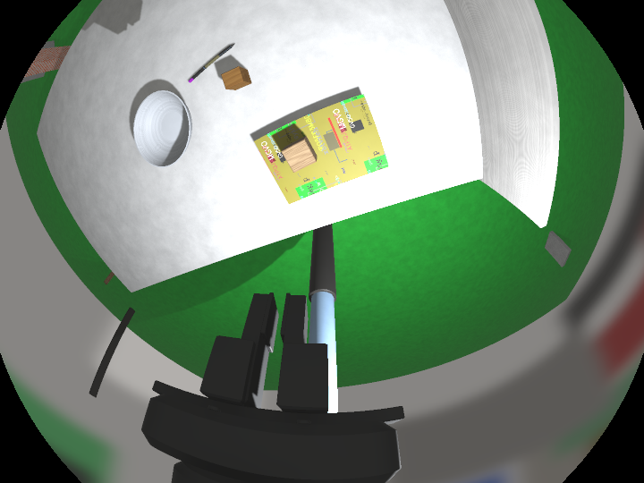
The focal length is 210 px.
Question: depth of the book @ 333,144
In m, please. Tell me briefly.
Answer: Approximately 0.381 m.

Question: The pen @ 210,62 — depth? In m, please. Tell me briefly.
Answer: Somewhere near 0.277 m.

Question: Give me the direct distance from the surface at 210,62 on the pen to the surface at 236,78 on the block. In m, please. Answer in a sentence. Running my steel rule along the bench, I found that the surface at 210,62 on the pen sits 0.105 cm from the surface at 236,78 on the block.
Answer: I think there's been a mix-up: it looks like 0.105 m, not 0.105 cm.

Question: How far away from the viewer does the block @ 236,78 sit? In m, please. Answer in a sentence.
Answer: The block @ 236,78 sits about 0.275 m away.

